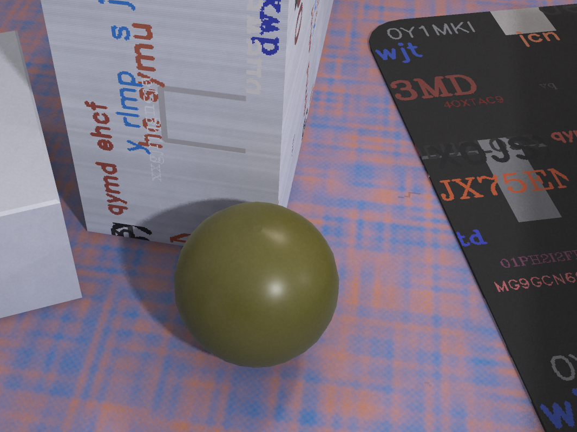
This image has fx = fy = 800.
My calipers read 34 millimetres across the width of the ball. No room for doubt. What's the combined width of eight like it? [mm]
That comes to 272 millimetres.
